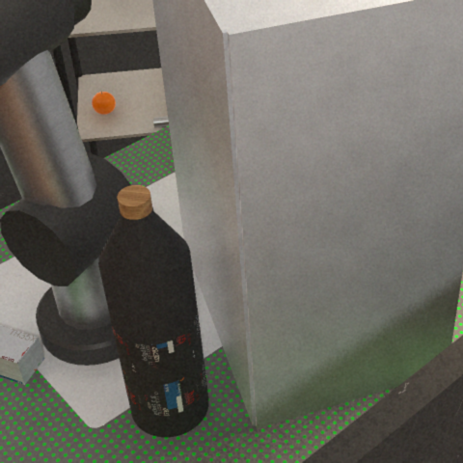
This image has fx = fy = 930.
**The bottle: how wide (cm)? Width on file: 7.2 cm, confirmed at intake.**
7.2 cm wide.

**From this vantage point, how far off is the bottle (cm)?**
The camera is 75.9 cm from the bottle.

